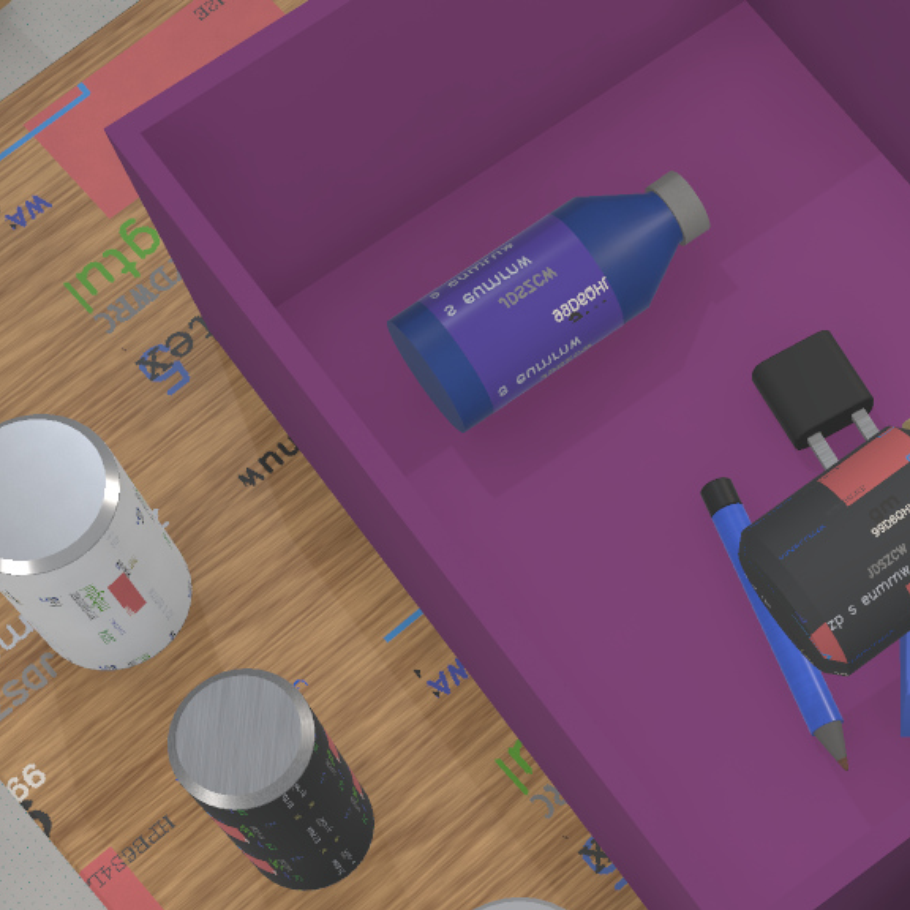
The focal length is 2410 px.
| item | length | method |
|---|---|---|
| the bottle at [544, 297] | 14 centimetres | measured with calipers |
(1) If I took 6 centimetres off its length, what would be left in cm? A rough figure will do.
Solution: 8 centimetres
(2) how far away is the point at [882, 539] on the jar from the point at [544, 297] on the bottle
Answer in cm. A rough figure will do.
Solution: 20 centimetres
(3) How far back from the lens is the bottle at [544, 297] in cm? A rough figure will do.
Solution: 98 centimetres
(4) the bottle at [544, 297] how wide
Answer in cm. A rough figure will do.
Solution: 5 centimetres
